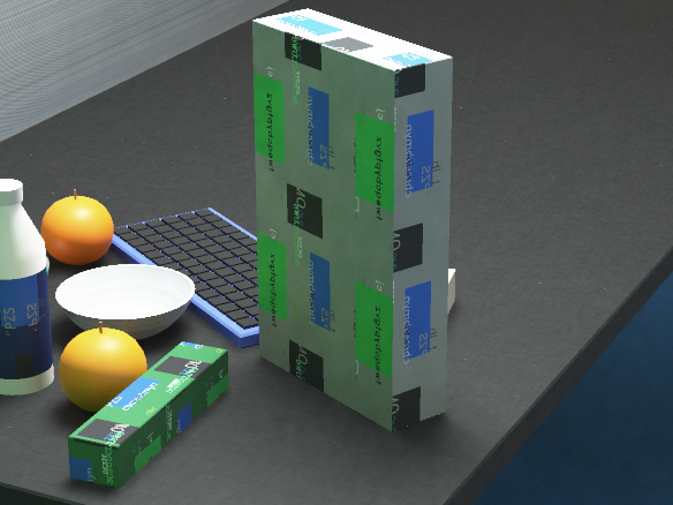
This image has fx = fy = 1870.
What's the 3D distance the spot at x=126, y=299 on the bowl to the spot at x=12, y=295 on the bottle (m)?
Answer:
0.21 meters
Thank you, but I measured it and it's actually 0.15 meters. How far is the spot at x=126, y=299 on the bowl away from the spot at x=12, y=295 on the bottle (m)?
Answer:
0.15 meters
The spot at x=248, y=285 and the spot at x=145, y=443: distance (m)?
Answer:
0.23 meters
